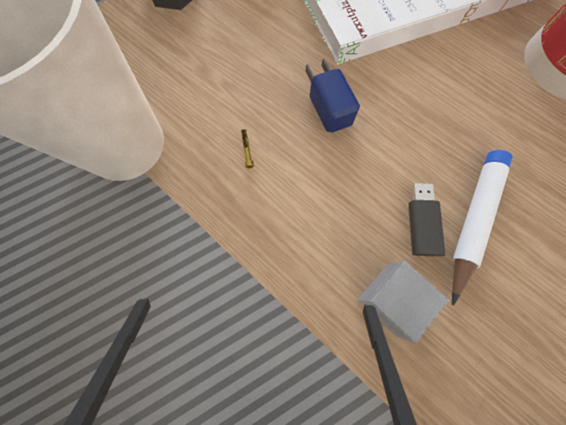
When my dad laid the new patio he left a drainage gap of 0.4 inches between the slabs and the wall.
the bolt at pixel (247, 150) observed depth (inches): 8
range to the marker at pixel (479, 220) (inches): 7
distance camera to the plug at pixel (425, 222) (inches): 7
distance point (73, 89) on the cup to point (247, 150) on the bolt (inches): 4
